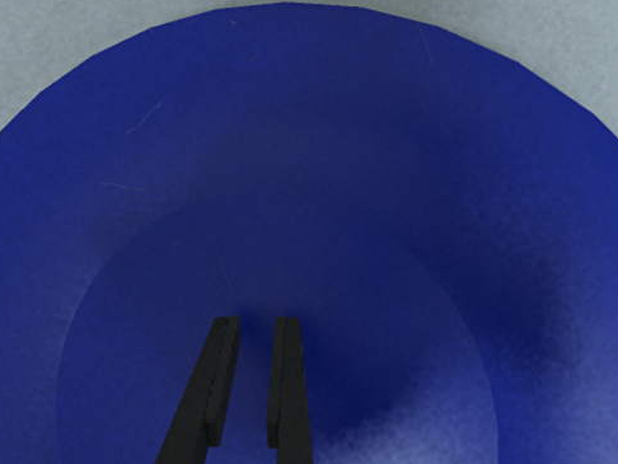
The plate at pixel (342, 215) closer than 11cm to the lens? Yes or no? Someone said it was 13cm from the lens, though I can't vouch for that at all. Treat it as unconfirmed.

yes

